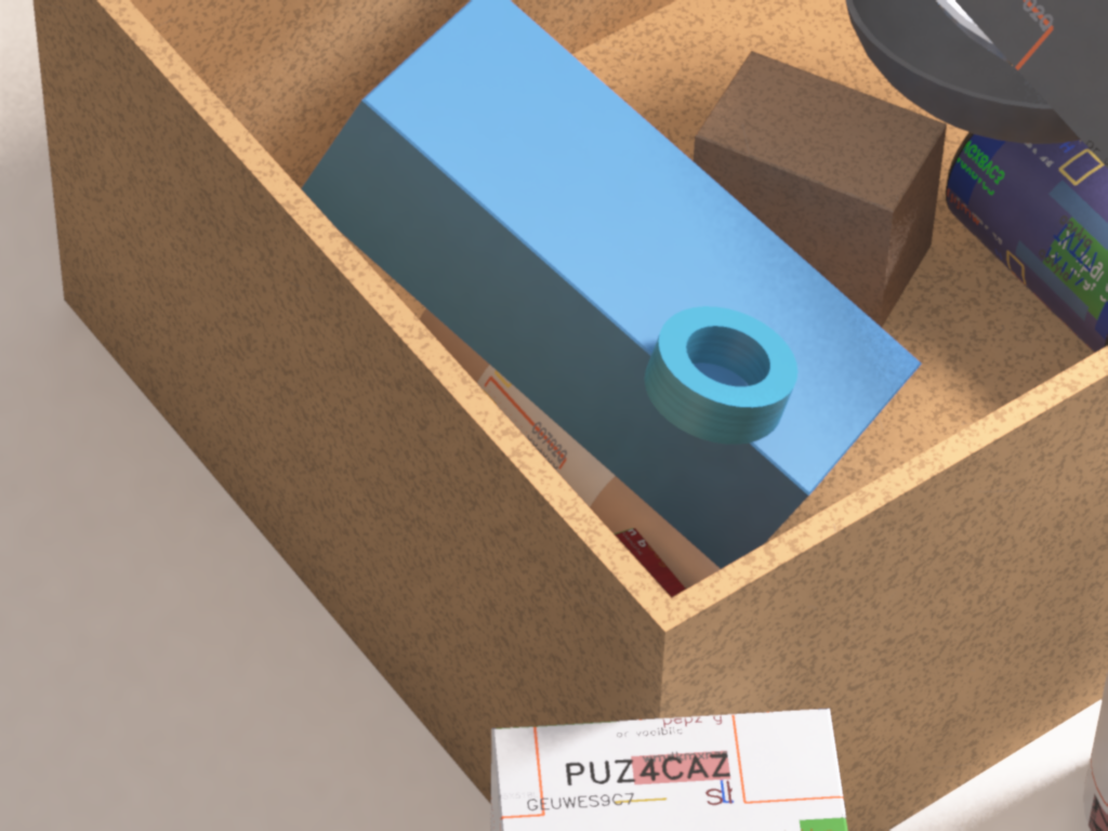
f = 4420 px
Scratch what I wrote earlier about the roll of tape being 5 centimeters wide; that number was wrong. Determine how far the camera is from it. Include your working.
Physical span ~ 5.2 cm
Endpoints: (653, 348), (787, 401)
Span in pixels = sqrt((787 - 653)**2 + (401 - 348)**2) = 144 px
Distance = focal length * physical span / span in pixels = 4420 * 5.2 / 144 = 159.6 cm
